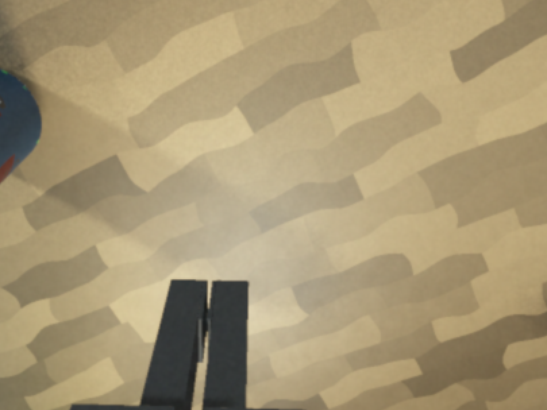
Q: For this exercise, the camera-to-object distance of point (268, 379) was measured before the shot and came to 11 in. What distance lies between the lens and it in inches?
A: 11 in.
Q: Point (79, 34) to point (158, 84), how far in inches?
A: 1.3 in.
